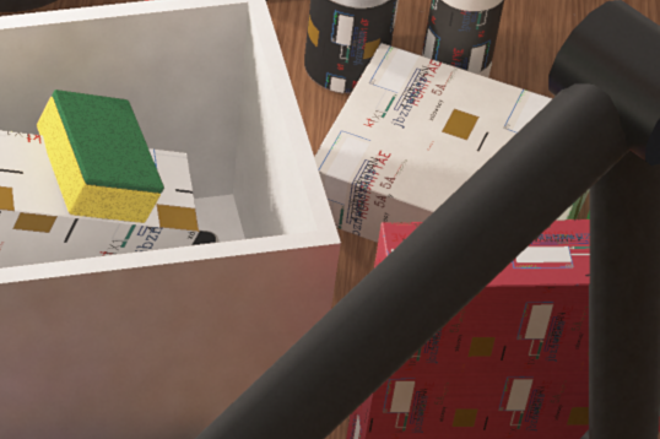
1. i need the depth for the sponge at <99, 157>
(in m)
It's 1.49m away.
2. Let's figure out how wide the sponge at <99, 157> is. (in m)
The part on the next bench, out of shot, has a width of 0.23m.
My estimate is 0.07m.
